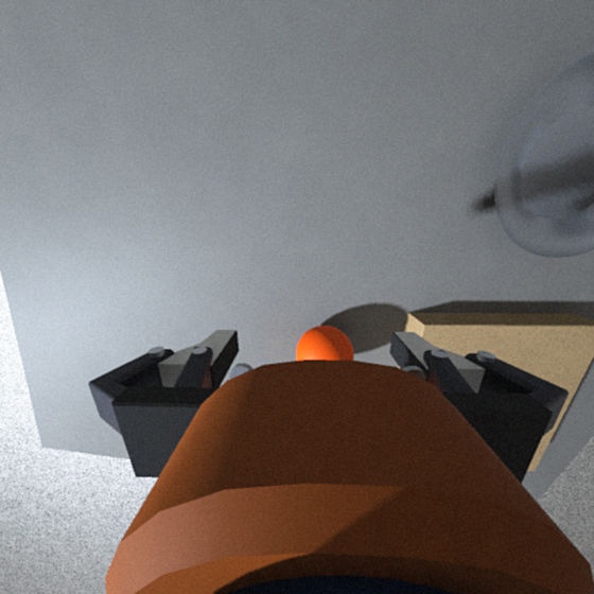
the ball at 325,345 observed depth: 186 mm
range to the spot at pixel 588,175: 183 mm
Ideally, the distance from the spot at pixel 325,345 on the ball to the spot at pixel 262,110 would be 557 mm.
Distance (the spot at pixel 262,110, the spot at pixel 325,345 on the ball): 201 mm
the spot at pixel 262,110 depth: 172 mm
